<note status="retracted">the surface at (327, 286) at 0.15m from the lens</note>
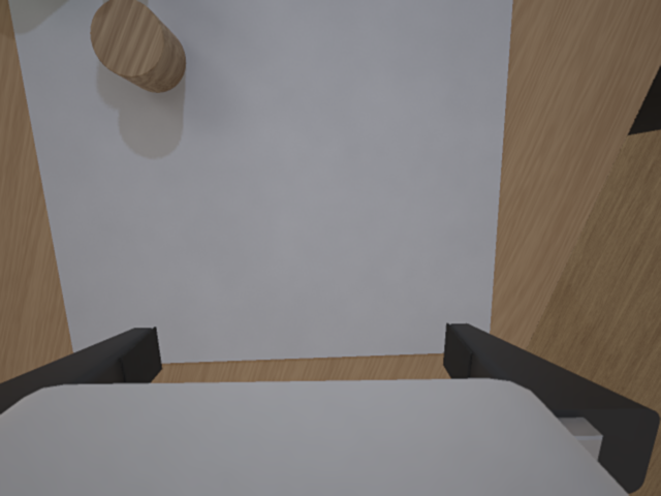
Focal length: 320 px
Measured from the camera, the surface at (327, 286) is 0.186m away.
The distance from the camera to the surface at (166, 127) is 0.168m.
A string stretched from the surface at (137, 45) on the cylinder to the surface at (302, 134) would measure 0.08m.
